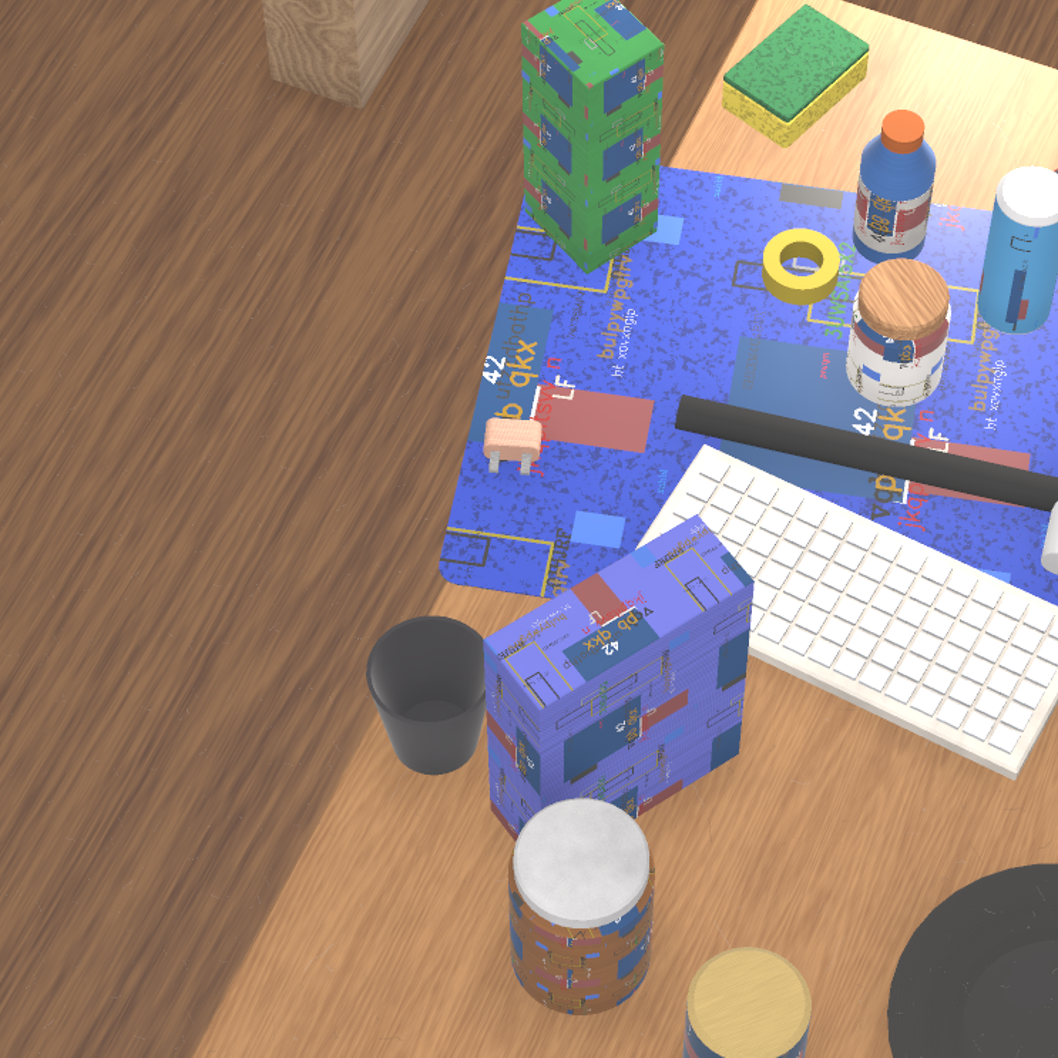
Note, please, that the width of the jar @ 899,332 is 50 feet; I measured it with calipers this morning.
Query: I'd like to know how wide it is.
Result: Roughly 0.2 feet. The 50 feet figure must have the wrong number or unit.
